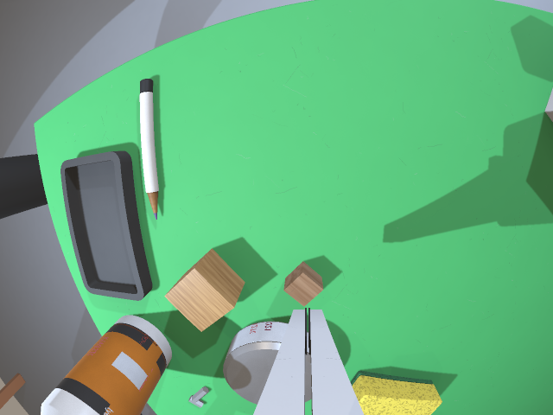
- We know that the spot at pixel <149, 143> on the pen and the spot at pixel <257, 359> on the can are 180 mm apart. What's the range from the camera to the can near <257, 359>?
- 184 mm from the camera.
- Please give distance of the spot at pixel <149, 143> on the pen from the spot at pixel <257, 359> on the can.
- That's given as 180 mm.
